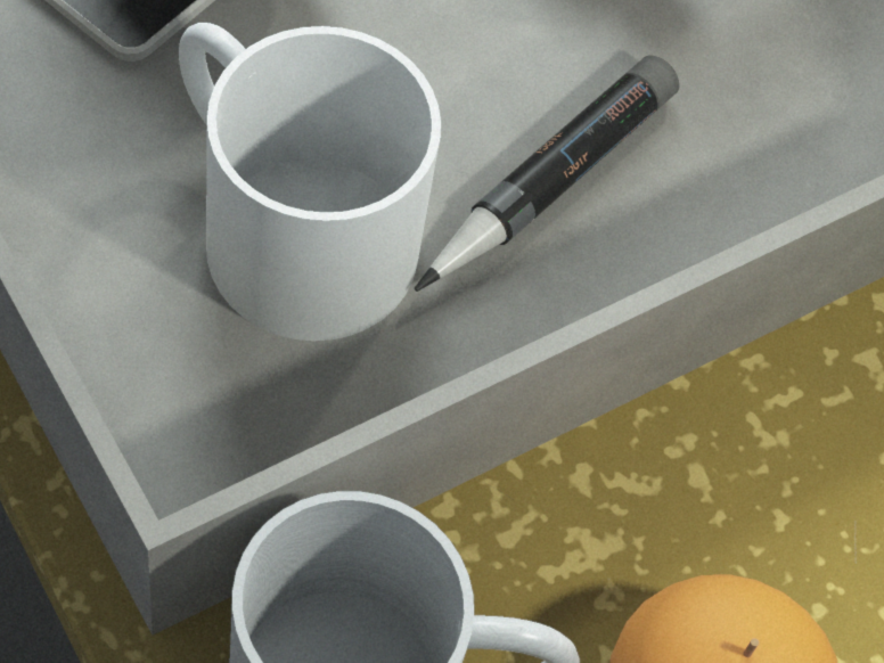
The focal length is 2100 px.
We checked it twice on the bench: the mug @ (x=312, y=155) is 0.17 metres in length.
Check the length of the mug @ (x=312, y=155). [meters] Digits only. 0.17
